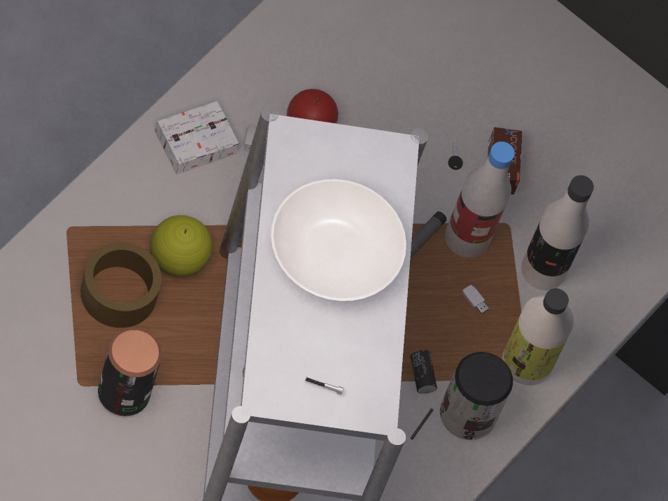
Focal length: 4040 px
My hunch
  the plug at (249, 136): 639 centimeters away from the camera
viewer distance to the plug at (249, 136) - 526 centimeters
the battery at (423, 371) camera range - 513 centimeters
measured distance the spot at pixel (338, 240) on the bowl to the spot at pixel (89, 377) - 45 centimeters
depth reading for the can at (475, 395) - 503 centimeters
